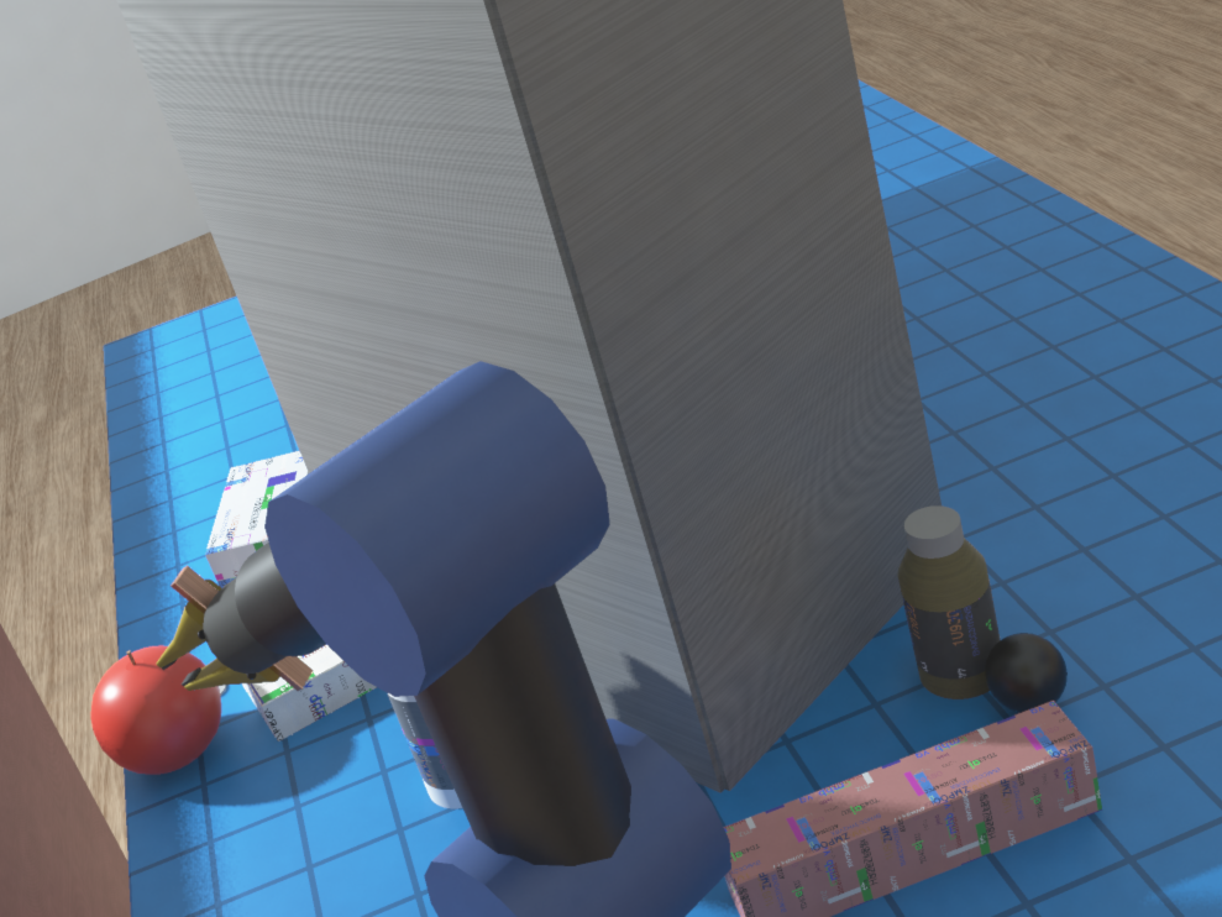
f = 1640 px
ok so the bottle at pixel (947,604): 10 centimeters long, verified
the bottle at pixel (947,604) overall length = 10 centimeters.
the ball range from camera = 77.4 centimeters.
